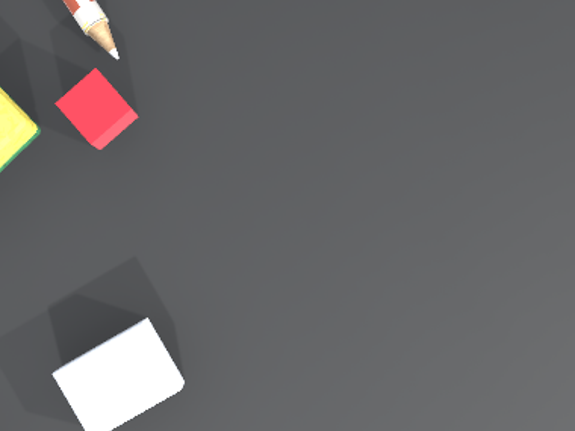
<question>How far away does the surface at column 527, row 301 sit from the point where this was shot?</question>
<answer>41.1 cm.</answer>
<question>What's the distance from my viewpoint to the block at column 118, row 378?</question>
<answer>37.7 cm.</answer>
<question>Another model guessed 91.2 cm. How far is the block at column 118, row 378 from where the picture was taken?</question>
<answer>37.7 cm.</answer>
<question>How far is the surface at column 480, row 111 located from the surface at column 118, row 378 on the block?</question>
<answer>21.8 cm.</answer>
